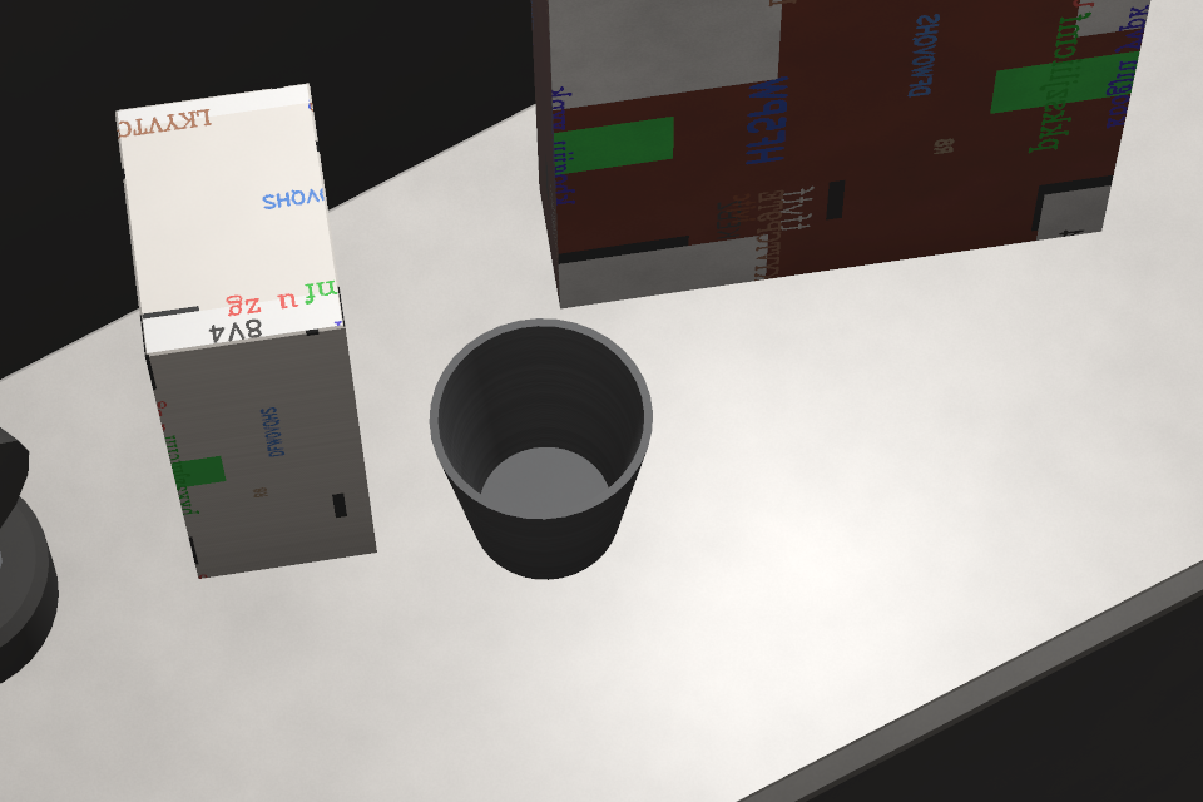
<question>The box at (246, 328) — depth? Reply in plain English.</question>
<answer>That's 129 cm.</answer>
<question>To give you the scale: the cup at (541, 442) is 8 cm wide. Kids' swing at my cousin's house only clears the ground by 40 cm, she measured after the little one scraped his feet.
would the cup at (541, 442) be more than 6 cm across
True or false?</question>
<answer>True</answer>
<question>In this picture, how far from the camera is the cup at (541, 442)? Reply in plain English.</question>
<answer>The depth is 155 cm.</answer>
